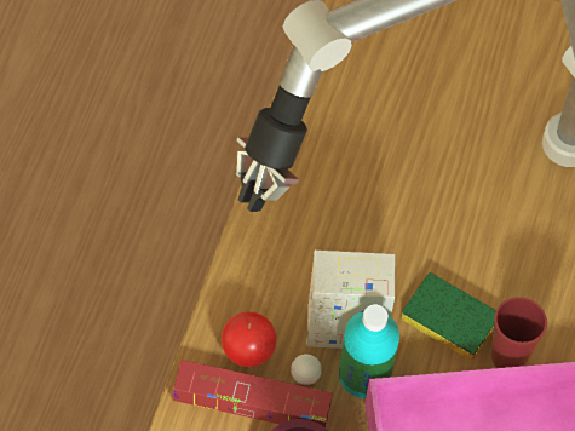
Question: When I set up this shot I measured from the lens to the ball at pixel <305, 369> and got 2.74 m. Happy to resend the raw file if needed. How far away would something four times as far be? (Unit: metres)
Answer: 10.96 m.

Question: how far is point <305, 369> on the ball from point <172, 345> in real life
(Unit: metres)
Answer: 1.09 m.

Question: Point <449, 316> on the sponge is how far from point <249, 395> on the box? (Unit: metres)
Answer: 0.31 m.

